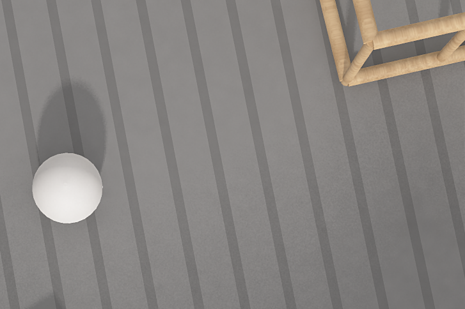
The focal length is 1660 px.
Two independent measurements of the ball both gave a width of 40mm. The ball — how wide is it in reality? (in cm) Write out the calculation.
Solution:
Real size ≈ 4.0 cm (as stated)
Answer: 4.0 cm
